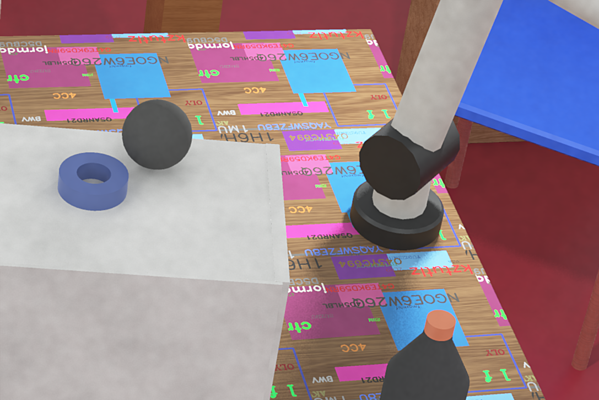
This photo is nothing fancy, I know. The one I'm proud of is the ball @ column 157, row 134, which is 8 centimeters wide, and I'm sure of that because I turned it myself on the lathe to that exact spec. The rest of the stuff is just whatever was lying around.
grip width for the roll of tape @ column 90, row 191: 8 centimeters
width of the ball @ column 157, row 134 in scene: 8 centimeters
